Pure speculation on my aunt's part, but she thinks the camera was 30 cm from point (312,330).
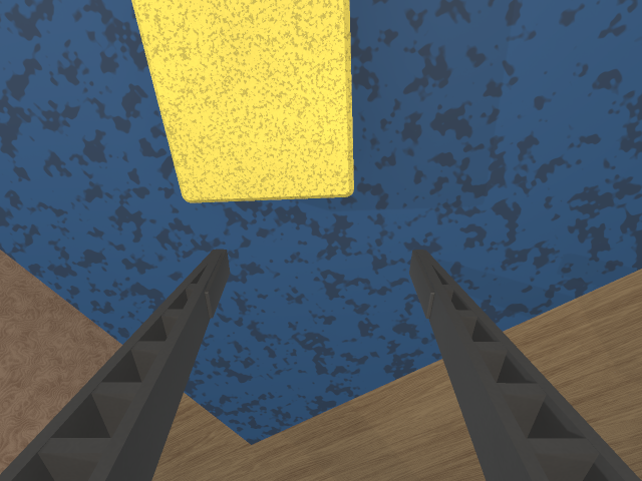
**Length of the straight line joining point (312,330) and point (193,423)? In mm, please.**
1253

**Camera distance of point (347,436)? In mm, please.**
1240

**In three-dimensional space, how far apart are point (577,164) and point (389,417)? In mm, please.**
1181

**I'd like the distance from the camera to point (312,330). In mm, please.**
227

